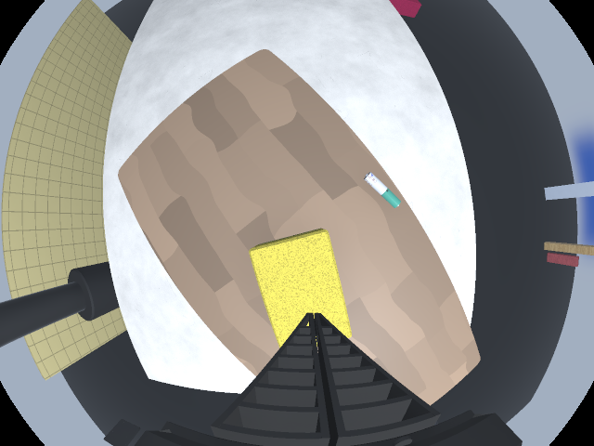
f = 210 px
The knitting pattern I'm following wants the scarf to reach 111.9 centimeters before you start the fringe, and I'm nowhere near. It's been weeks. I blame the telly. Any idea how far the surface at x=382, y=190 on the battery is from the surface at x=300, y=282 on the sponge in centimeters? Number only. 11.8
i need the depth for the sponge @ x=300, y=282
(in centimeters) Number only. 17.1
